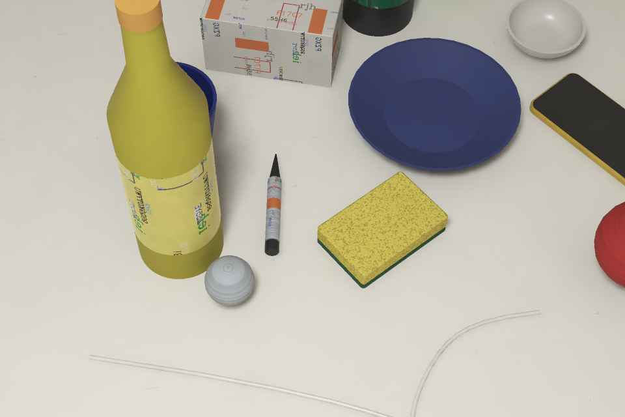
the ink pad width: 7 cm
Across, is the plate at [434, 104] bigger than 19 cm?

no

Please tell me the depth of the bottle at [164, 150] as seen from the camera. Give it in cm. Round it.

76

